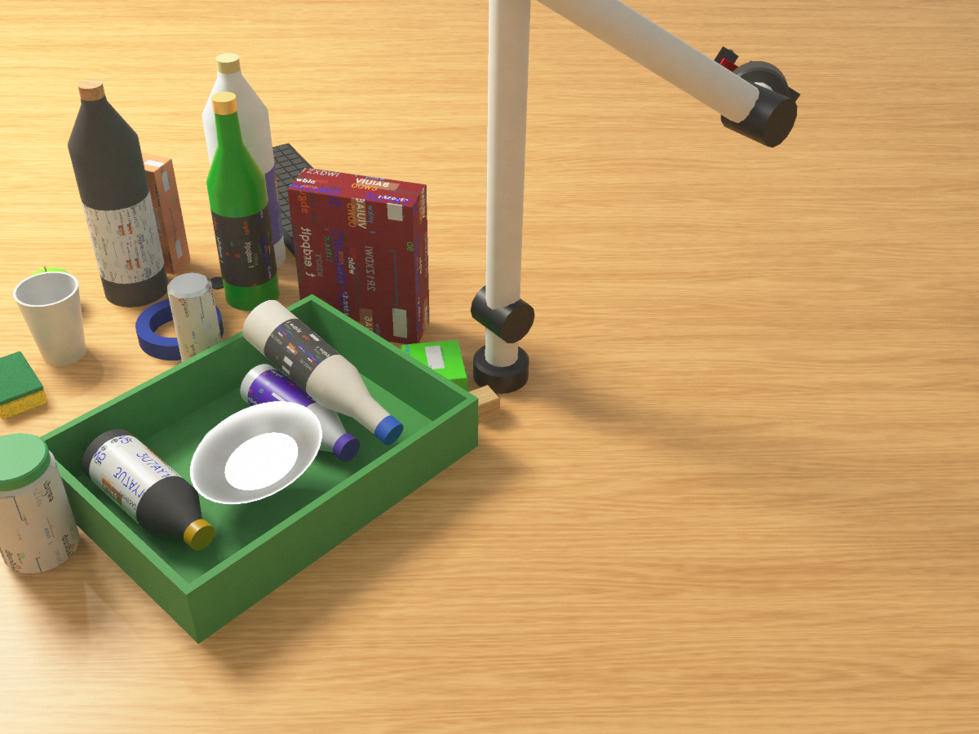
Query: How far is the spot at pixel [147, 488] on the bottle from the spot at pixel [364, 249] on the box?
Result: 414 mm
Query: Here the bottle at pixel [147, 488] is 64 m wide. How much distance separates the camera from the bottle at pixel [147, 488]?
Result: 1141 mm
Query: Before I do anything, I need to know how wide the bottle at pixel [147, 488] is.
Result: I think there's been a mix-up: it looks like 64 mm, not 64 m.
